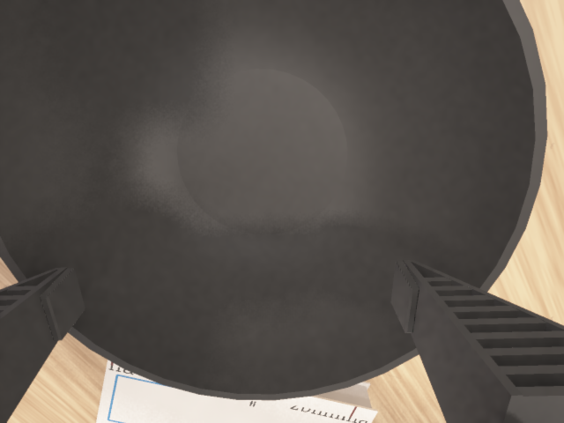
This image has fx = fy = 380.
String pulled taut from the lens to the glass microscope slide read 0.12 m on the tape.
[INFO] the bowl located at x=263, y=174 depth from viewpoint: 0.14 m
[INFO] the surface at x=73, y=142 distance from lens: 0.118 m
